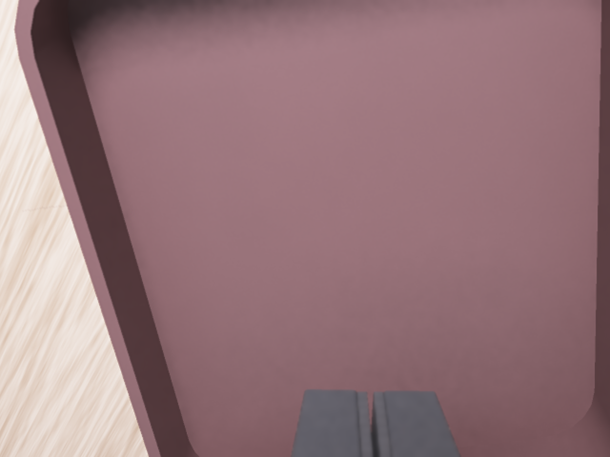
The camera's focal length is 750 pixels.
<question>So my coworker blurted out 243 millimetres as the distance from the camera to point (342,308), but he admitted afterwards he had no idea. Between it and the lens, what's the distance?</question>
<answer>250 millimetres</answer>
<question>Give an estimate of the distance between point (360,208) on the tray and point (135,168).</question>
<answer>70 millimetres</answer>
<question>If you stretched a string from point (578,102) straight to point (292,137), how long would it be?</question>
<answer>85 millimetres</answer>
